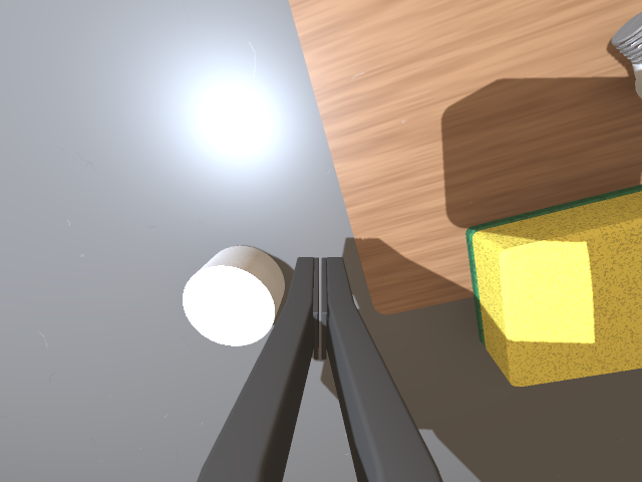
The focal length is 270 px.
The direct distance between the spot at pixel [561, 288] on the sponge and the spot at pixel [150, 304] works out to 19.8 cm.
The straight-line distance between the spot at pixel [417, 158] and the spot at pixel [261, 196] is 7.4 cm.
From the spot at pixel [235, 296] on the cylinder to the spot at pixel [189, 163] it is 6.6 cm.
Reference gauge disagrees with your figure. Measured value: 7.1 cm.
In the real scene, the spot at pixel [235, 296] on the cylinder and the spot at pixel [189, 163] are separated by 7.1 cm, point to point.
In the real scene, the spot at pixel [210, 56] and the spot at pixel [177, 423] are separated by 24.1 cm, point to point.
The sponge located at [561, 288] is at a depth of 11.1 cm.
